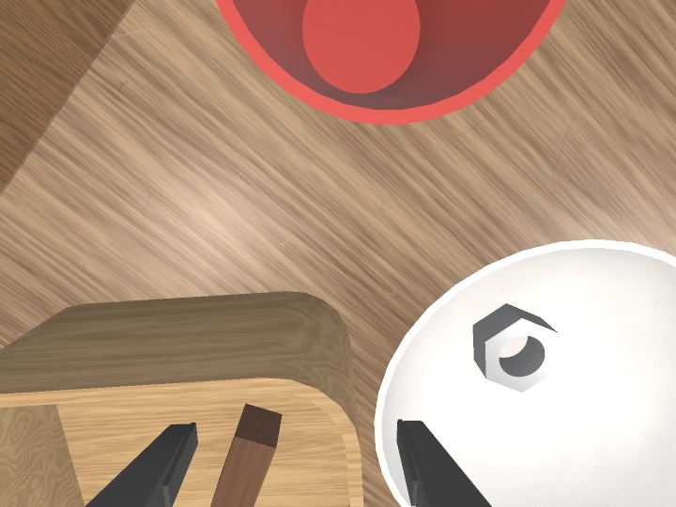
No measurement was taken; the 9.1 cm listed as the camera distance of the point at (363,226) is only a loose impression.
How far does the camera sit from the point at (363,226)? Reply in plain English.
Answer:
Around 18.9 cm.
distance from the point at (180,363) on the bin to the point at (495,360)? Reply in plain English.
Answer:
approx 13 cm
